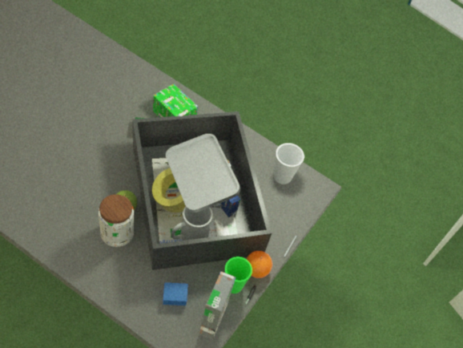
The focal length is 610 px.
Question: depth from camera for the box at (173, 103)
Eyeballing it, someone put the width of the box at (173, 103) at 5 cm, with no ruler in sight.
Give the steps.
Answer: Physical span ≈ 10.6 cm
Opposite edges: (153, 101), (189, 99)
Apparent span = √((189 - 153)² + (101 - 99)²) = 36 px
Distance = focal length · physical span / apparent span = 610 · 10.6 / 36 = 179.6 cm
